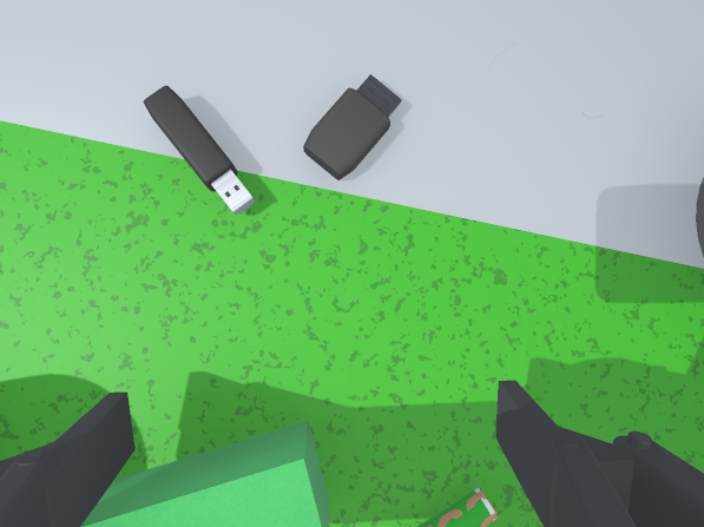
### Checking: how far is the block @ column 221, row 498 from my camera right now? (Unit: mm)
around 121 millimetres

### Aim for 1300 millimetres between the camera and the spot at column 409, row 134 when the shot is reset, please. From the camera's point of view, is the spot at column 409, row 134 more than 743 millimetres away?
nope

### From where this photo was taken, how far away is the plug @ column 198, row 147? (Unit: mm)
around 157 millimetres

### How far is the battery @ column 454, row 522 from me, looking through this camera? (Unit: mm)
around 155 millimetres

